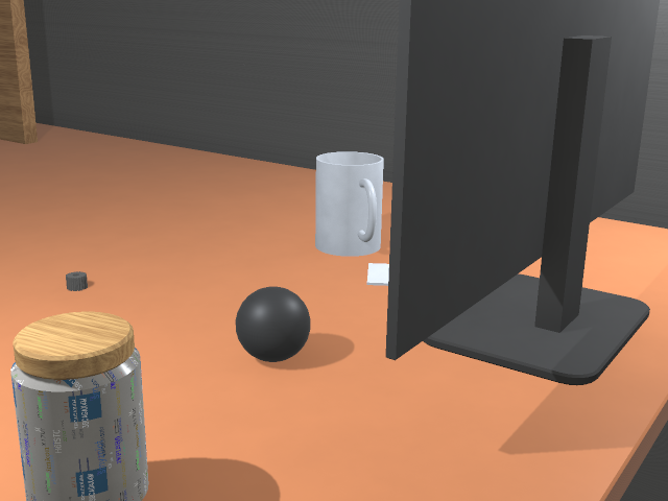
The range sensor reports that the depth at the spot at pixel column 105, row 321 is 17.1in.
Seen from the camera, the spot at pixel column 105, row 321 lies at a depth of 17.1in.
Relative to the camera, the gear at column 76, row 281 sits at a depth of 29.6in.
